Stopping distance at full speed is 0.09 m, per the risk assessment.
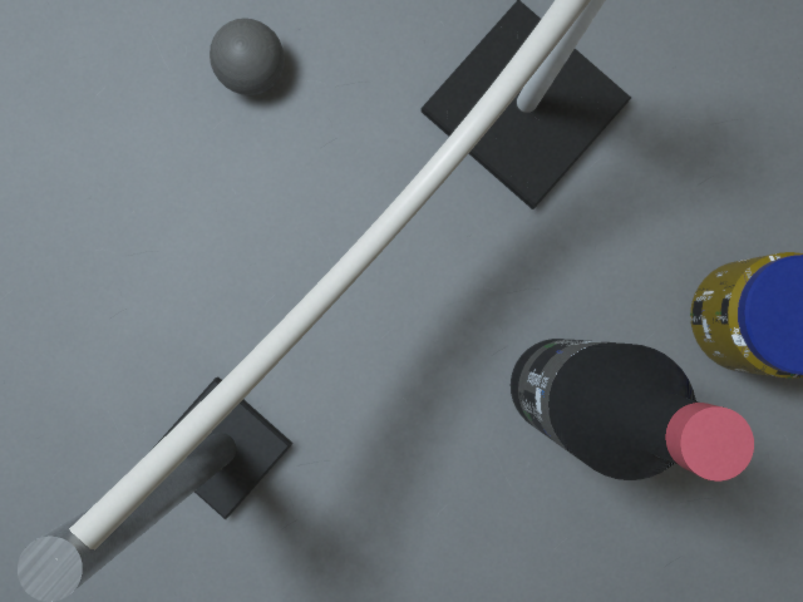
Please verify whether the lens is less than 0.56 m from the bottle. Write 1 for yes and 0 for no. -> 1
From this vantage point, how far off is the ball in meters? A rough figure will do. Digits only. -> 0.56
